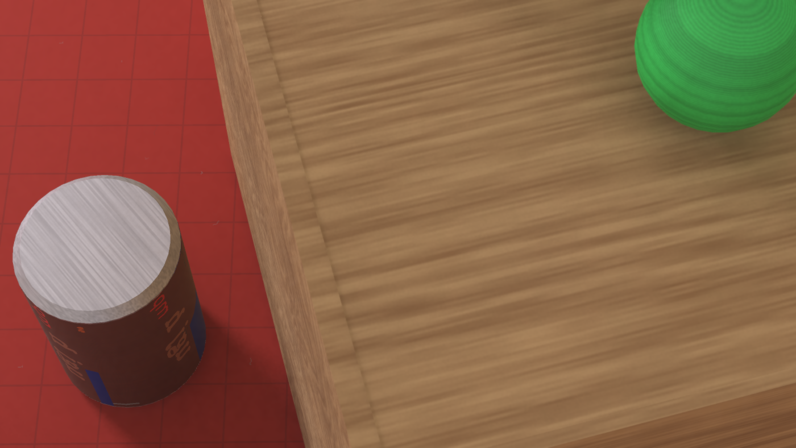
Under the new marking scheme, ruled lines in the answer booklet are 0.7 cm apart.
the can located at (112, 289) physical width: 7.3 cm
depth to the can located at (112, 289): 59.2 cm
